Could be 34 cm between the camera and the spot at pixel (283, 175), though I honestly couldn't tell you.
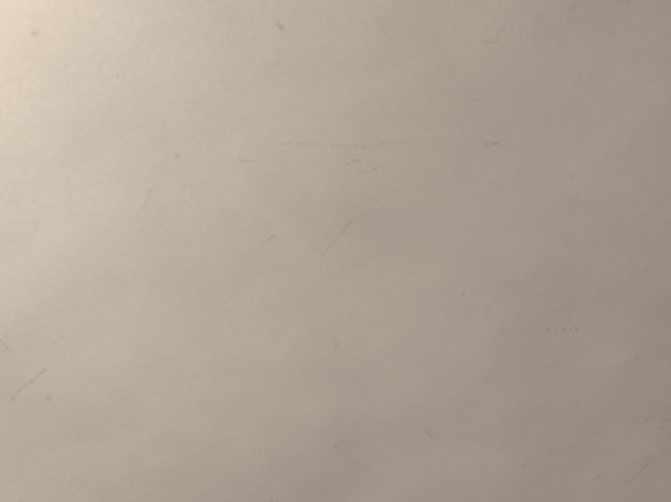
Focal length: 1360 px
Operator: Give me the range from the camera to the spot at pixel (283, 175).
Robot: approx. 26.1 cm
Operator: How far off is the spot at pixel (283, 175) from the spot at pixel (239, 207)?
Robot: approx. 1 cm
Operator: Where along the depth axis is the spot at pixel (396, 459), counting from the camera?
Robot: approx. 34.9 cm
